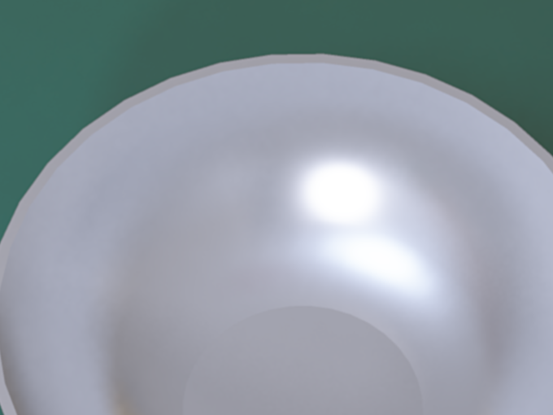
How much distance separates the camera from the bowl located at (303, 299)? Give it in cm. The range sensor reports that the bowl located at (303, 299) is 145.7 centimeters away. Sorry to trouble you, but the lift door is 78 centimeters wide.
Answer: 145.7
